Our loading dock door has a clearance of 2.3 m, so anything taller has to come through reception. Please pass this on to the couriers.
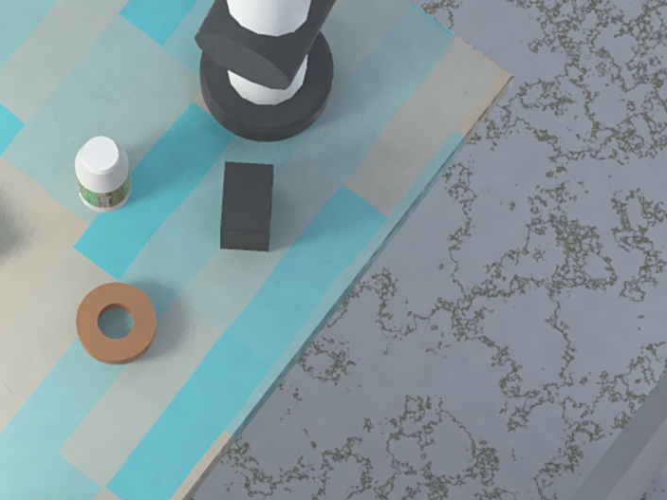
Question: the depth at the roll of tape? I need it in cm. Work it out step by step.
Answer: True span ~ 6.8 cm
Edge pixels: (76, 324), (156, 324)
Span in the image = 156 - 76 = 80 px
Focal length ~ 3430 px
Distance from the camera = focal length * true span / span in the image = 3430 * 6.8 / 80 = 291.6 cm
